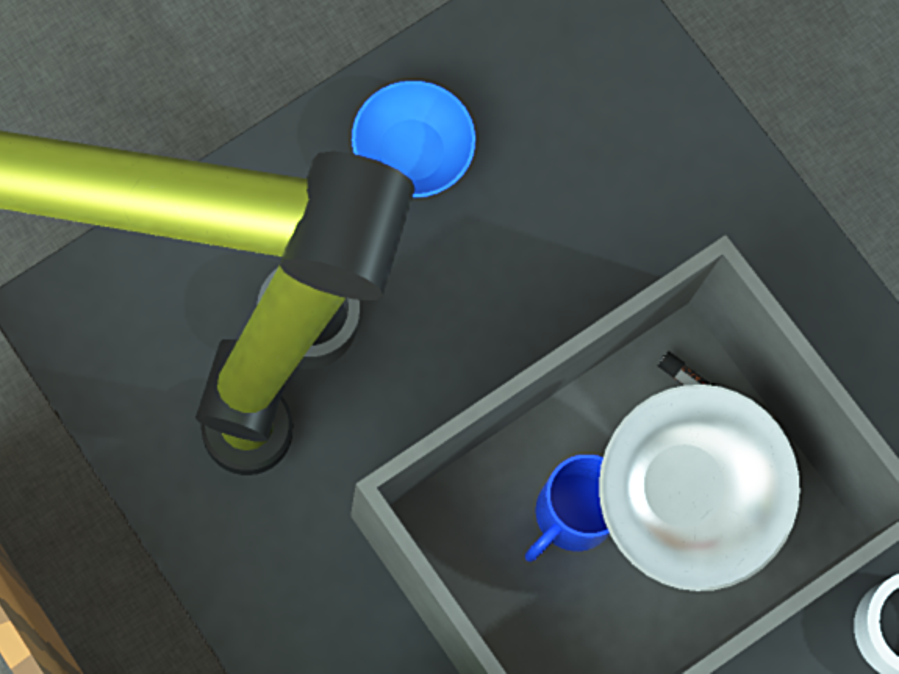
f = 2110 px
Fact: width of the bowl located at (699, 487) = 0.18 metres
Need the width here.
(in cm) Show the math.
True span ≈ 18.0 cm, as given
No estimate is needed, so the answer is 18.0 cm.
